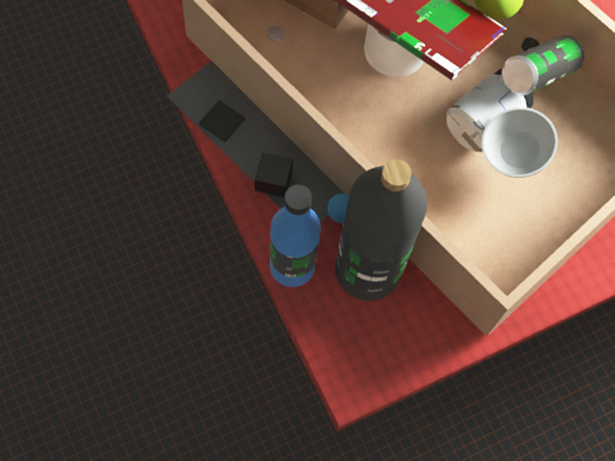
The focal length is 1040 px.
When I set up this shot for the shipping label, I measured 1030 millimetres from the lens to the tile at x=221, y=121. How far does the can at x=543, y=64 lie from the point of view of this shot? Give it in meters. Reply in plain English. Depth: 0.97 m.
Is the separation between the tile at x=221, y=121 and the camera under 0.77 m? Nope
